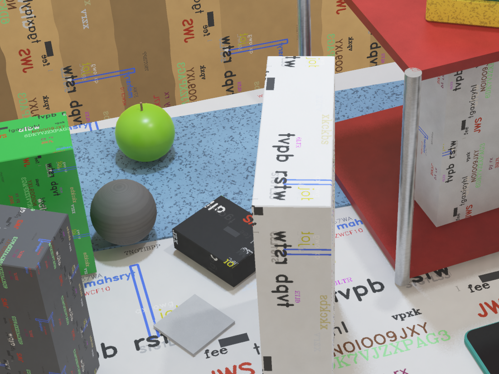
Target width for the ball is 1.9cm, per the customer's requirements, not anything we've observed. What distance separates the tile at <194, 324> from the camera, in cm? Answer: 104.1
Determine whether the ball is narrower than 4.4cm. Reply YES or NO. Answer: NO.
